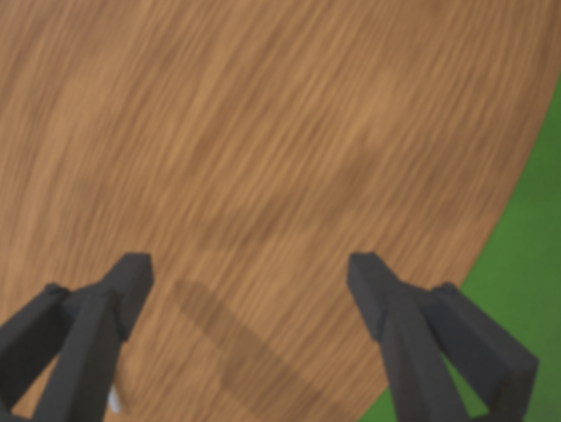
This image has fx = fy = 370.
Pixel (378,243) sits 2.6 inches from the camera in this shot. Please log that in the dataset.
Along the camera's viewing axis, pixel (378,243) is 2.6 inches out.
